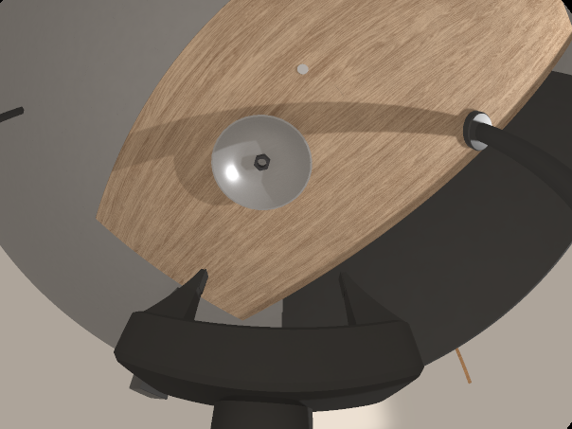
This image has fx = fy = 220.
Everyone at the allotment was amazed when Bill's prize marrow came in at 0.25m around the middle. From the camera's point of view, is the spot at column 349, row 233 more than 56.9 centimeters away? no
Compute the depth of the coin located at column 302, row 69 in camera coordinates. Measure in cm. 30.6
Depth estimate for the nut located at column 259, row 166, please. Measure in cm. 38.5
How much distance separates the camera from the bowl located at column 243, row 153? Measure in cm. 38
